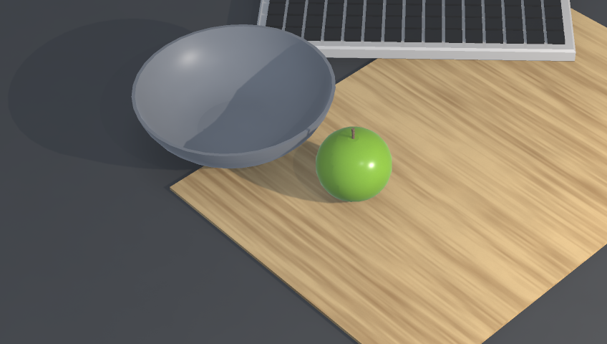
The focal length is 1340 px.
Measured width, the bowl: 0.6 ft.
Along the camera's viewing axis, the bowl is 4.2 ft out.
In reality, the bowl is 0.6 ft wide.
